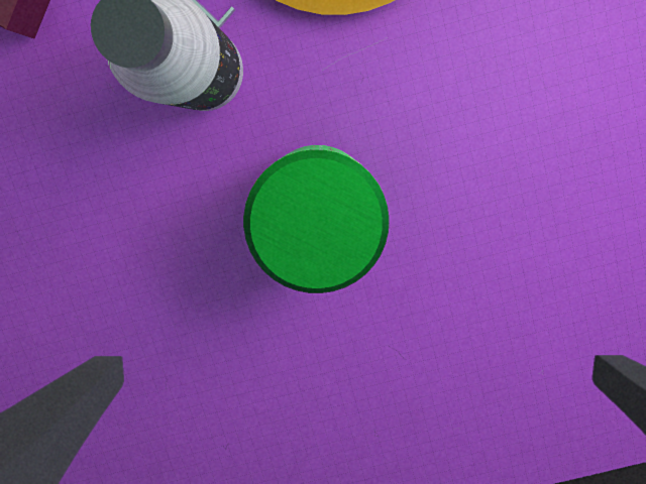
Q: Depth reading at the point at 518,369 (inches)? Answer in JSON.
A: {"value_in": 15.9}
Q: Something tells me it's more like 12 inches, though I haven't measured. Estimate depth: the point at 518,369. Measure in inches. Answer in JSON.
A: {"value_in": 15.9}
